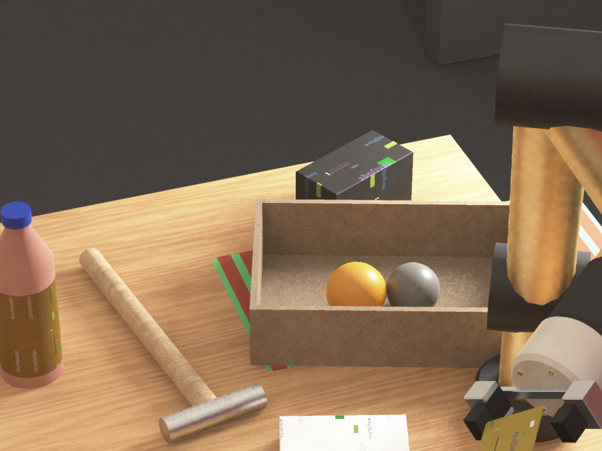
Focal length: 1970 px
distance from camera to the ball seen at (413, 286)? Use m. Around 2.11 m
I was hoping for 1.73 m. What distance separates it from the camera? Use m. Around 2.11 m
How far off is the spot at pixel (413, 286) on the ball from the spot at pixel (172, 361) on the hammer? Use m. Around 0.27 m
